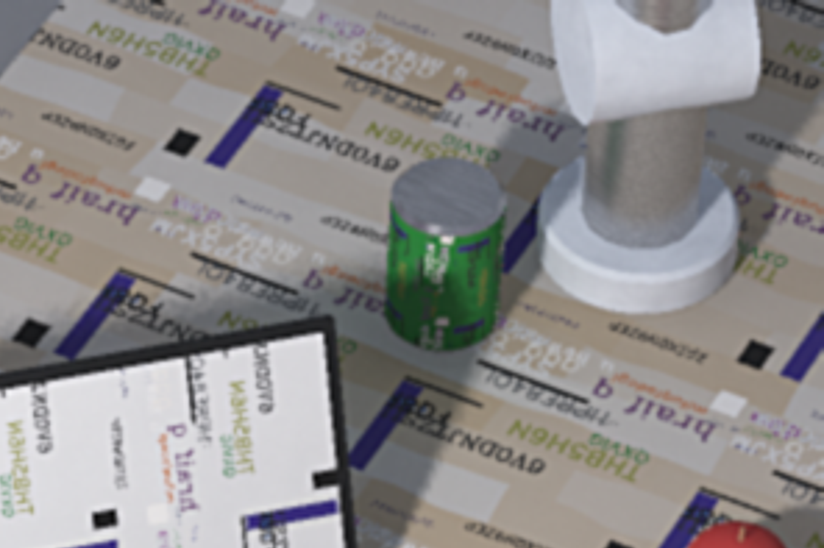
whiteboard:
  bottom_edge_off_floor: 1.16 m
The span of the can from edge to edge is 0.07 m.
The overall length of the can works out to 0.12 m.
